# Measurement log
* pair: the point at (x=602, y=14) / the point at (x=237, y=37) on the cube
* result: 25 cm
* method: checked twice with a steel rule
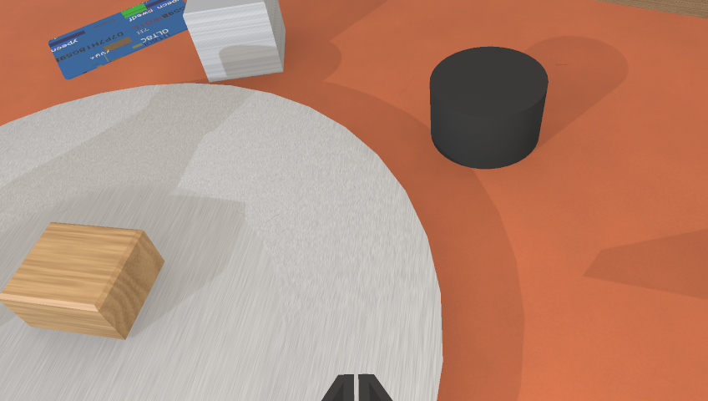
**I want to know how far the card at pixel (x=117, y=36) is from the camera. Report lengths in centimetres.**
43.8 cm

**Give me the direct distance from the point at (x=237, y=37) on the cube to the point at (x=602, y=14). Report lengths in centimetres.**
25 cm

